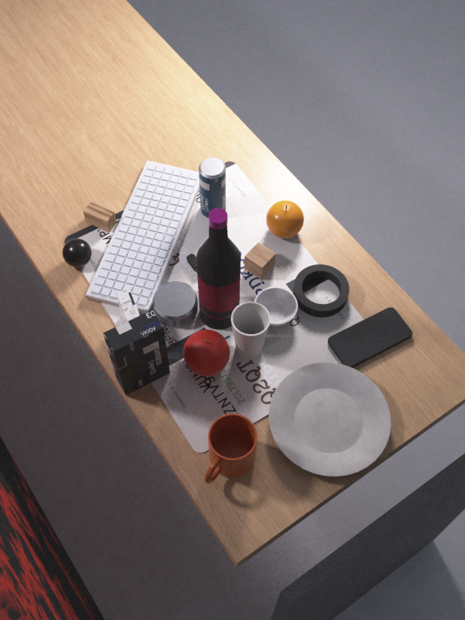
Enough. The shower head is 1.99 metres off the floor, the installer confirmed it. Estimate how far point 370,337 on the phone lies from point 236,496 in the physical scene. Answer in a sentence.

The vector from point 370,337 on the phone to point 236,496 has a length of 0.39 metres.

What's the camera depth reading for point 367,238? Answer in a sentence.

The camera is separated from point 367,238 by 2.527 metres.

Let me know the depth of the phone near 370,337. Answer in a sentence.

The camera is separated from the phone near 370,337 by 1.388 metres.

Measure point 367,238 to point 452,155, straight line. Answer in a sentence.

A straight line from point 367,238 to point 452,155 would be 0.513 metres long.

